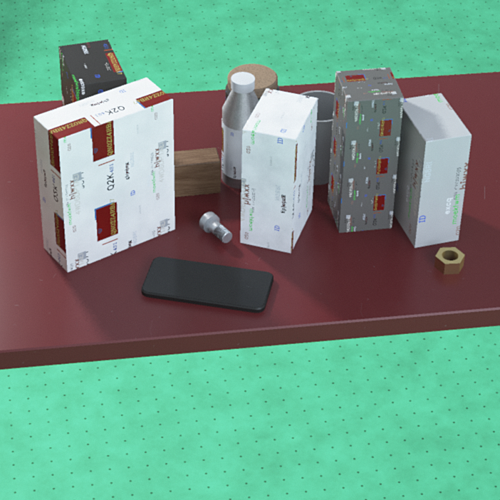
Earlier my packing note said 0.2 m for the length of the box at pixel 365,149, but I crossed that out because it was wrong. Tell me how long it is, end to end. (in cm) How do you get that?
Depth ≈ 200.0 cm
Opposite edges: (360, 230), (370, 69)
Span in the image = √((370 - 360)² + (230 - 69)²) = 161 px
Focal length ≈ 1610 px
Real span = depth × span in the image / focal length = 200.0 × 161 / 1610 = 20.0 cm
